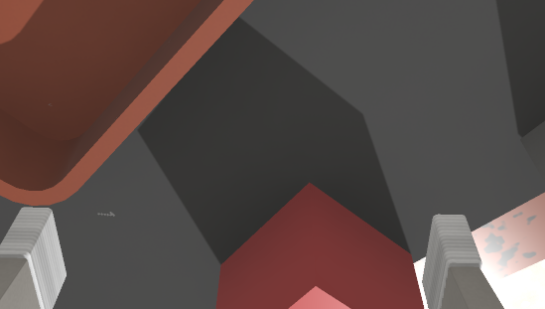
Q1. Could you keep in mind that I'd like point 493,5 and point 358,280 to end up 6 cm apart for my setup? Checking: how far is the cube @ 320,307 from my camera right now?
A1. 19 cm

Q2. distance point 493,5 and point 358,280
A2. 9 cm

